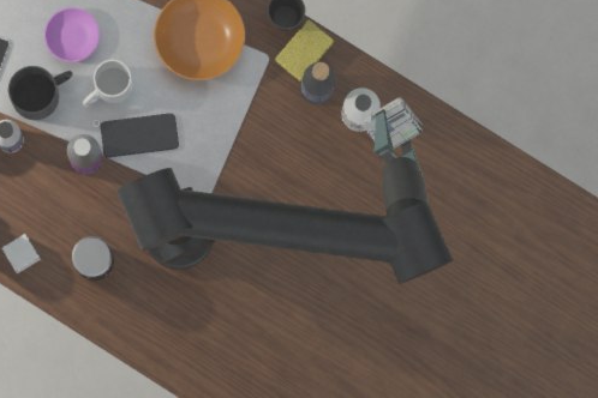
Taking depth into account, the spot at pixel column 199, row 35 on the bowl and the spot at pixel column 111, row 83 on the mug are 0.19 metres apart.
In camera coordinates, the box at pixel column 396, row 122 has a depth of 5.11 metres.
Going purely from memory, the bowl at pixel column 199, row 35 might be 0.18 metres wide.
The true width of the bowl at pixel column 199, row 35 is 0.17 metres.
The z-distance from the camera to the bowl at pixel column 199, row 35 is 5.48 metres.
